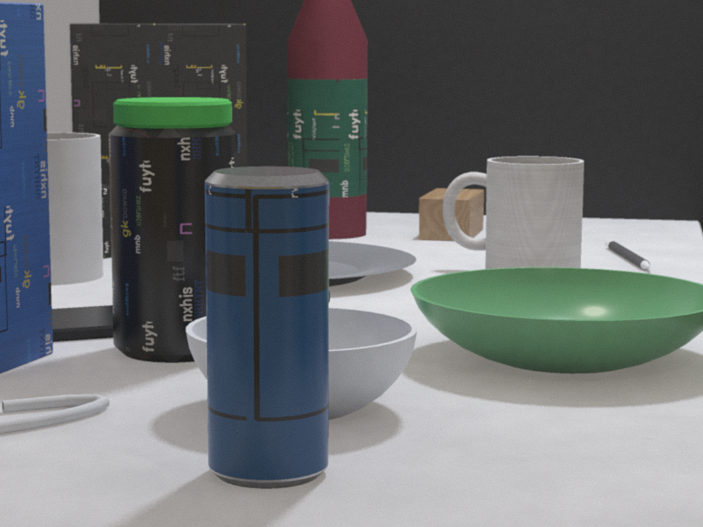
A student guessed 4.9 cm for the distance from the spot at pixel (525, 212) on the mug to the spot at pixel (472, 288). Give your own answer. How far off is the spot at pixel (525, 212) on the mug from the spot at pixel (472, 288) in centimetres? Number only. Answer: 22.3
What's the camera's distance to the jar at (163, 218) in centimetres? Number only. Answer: 85.4
